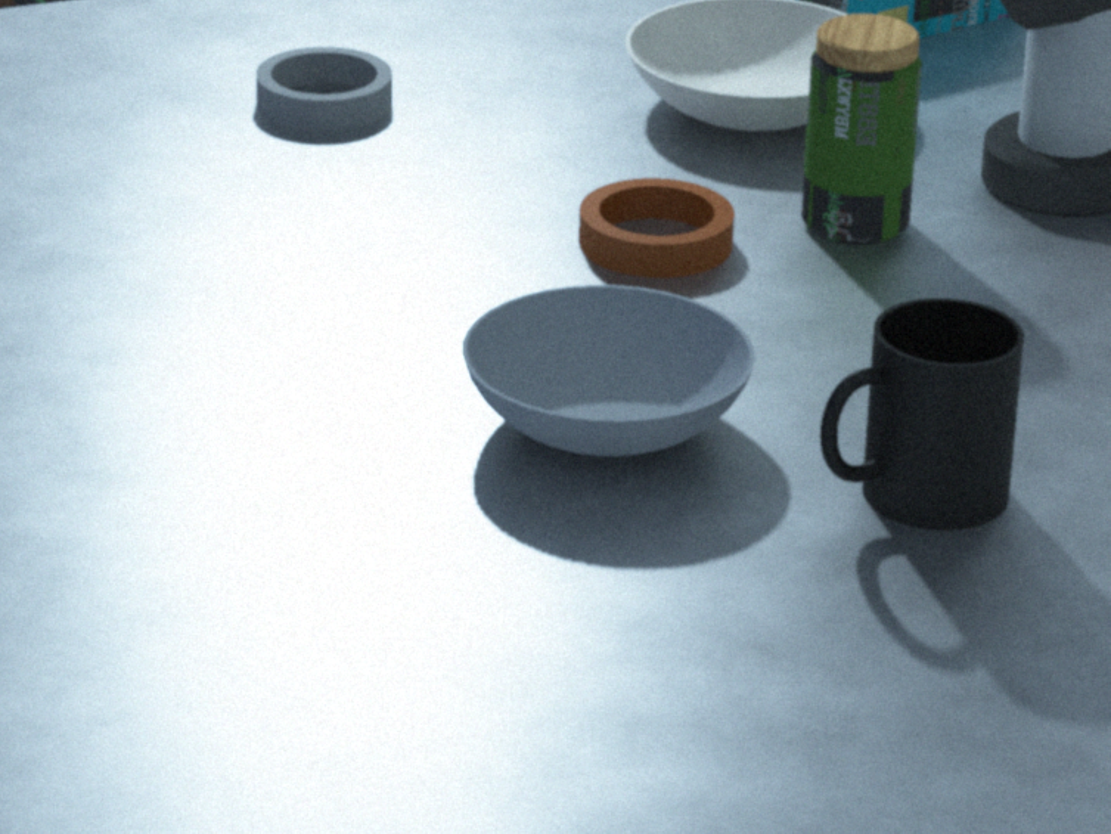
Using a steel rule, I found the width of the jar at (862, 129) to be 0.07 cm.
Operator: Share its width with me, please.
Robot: About 0.07 m, going by the photo. Is 0.07 cm a typo?
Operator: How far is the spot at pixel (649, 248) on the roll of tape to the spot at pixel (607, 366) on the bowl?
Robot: 0.15 m.
